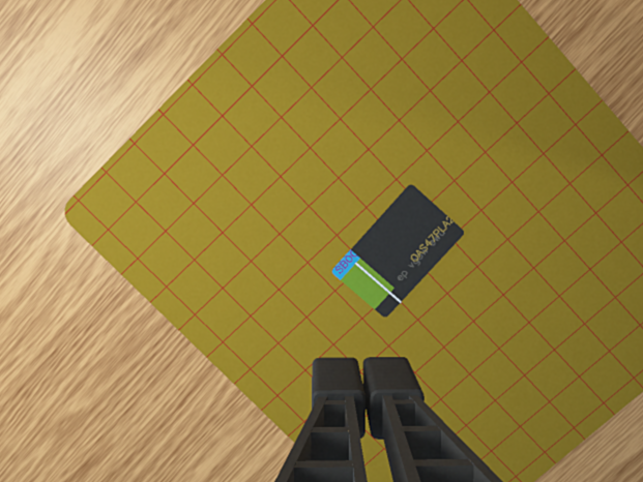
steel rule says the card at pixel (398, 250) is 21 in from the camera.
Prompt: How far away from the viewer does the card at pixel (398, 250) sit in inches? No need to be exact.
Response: 21 in

